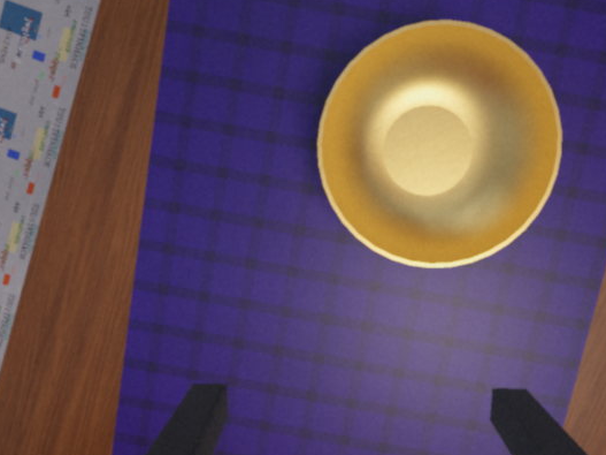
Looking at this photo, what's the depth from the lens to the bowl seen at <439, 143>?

16.1 in

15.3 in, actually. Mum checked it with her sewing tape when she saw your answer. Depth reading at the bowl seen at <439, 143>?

15.3 in

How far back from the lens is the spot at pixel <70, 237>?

16.6 in

